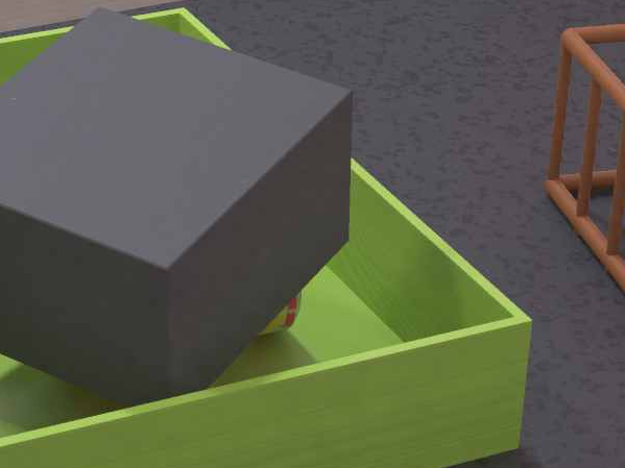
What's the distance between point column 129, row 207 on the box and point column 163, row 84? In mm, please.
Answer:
103
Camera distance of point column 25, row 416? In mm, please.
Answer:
1211
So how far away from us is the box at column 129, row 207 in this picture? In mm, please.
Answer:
1115
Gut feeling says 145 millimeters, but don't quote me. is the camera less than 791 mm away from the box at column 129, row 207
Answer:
no
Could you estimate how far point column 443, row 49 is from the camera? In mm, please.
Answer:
1626
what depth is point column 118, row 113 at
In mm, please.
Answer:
1177
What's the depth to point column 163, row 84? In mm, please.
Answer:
1197
